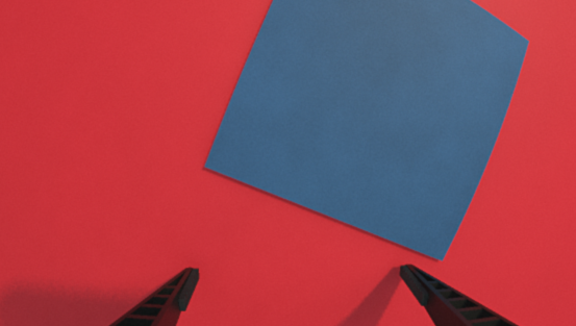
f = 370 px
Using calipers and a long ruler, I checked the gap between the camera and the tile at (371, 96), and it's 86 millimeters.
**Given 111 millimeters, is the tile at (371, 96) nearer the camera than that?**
yes

